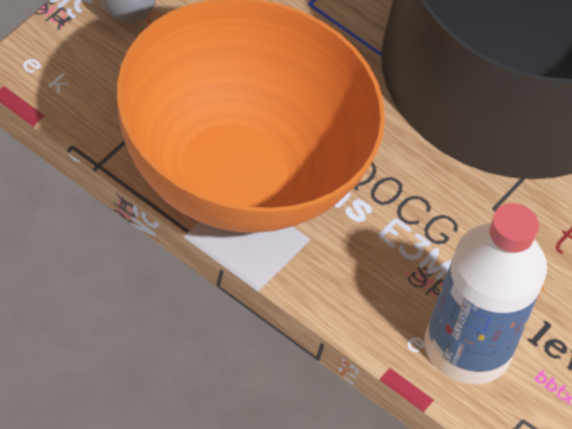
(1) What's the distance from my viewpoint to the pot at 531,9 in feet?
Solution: 7.2 ft
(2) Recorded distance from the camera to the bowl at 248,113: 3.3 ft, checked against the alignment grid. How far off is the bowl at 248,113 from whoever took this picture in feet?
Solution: 3.3 ft
